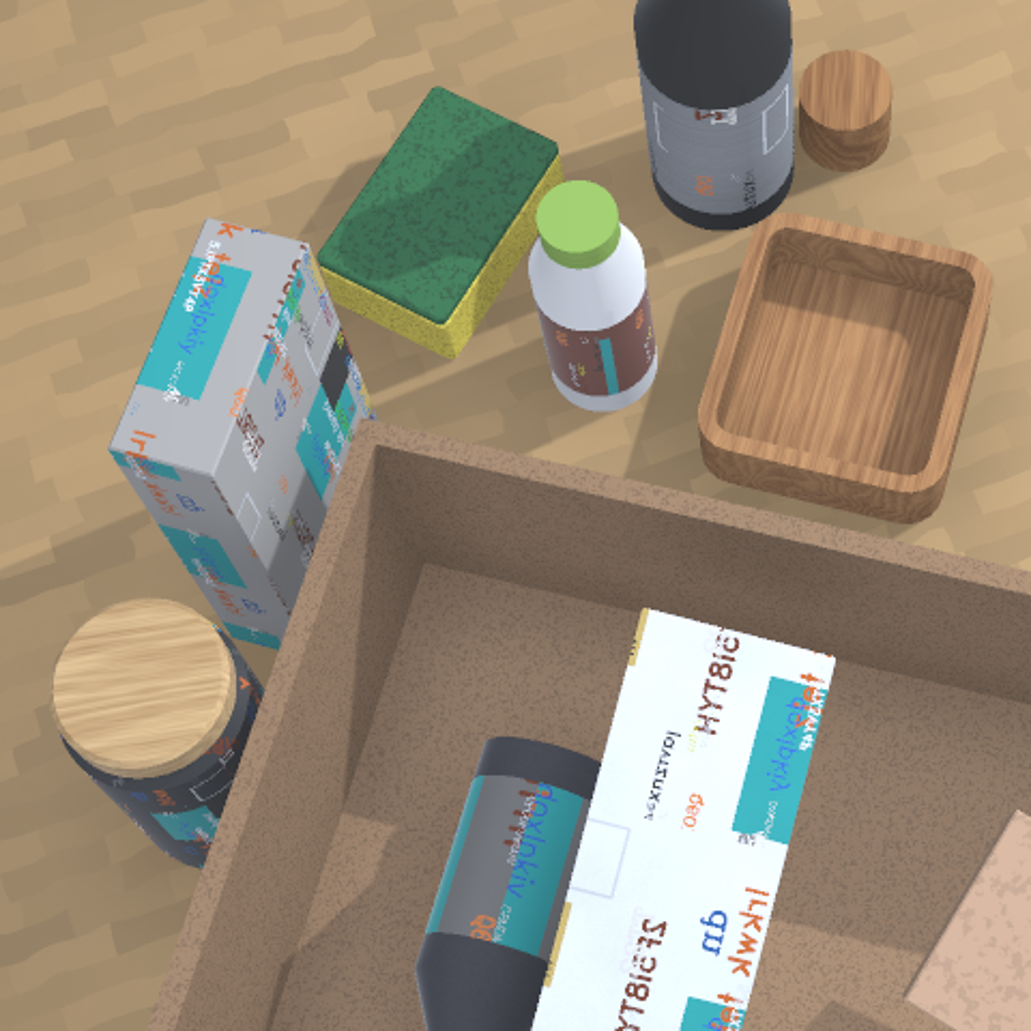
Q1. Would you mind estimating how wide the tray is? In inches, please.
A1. 4

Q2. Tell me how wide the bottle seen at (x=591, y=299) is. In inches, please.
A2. 1.6

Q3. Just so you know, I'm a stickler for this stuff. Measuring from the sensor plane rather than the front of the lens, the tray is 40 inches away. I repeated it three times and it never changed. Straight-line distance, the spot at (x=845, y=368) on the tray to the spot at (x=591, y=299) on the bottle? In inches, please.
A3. 5.2

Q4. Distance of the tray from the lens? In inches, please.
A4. 40

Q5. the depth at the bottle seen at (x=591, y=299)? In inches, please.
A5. 36.5

